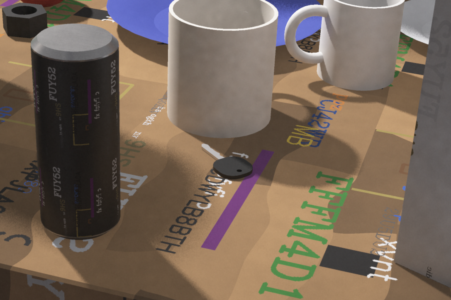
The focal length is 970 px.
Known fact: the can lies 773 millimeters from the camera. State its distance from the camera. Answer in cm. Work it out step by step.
Distance from the camera = 77.3 cm (given)
Answer: 77.3 cm
